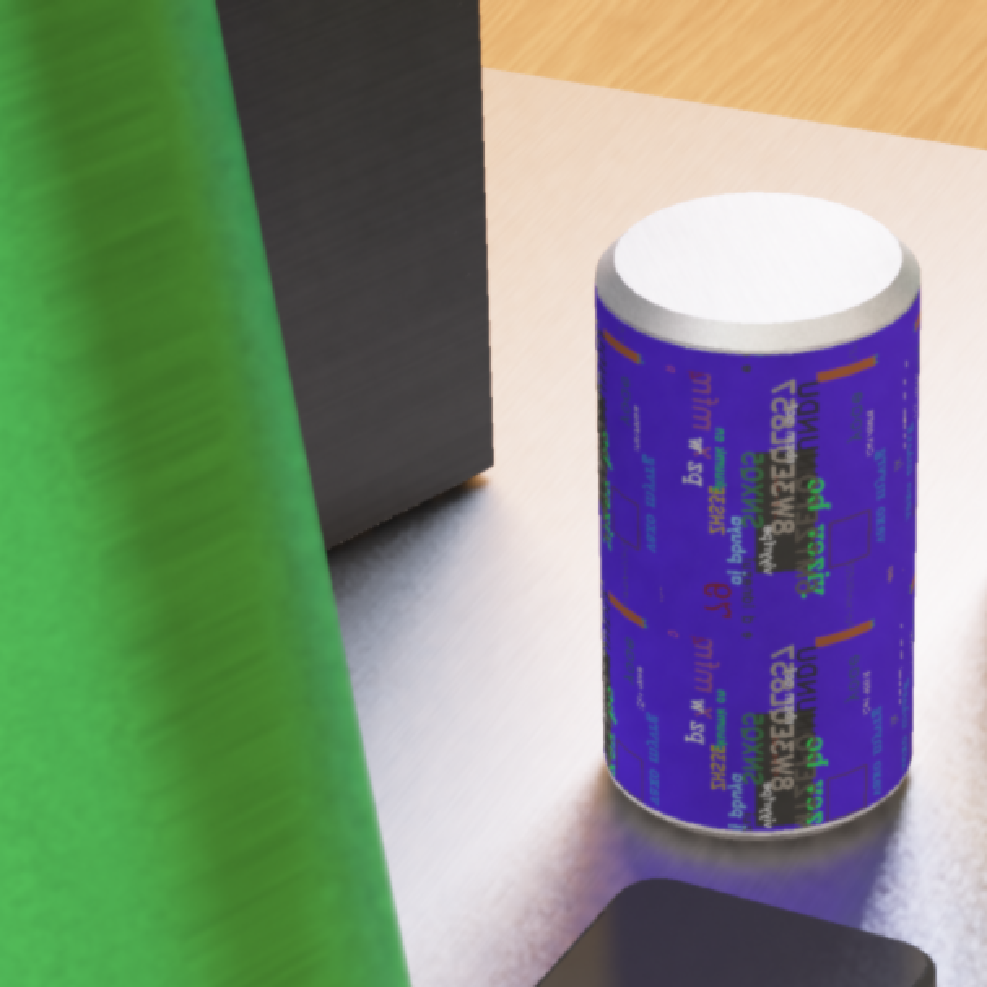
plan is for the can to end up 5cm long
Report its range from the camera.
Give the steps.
Actual size ≈ 13.4 cm
Edges: (757, 194), (757, 839)
Size in the image = 839 − 194 = 645 px
Focal length ≈ 4840 px
Distance from the camera = focal length × actual size ÷ size in the image = 4840 × 13.4 ÷ 645 = 100.6 cm
